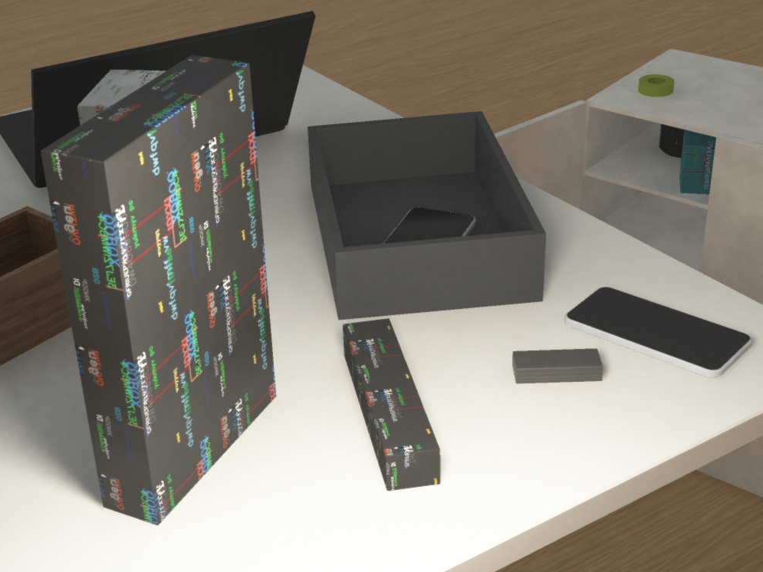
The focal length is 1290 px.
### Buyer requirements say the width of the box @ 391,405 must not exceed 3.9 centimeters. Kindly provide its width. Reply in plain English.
Measured across, the box @ 391,405 comes to 4.9 centimeters.

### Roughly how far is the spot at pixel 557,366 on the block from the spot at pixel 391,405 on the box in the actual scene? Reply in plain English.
As the crow flies, the spot at pixel 557,366 on the block to the spot at pixel 391,405 on the box is 16.8 centimeters.

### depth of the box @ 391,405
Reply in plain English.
The distance between the lens and the box @ 391,405 is 106 centimeters.

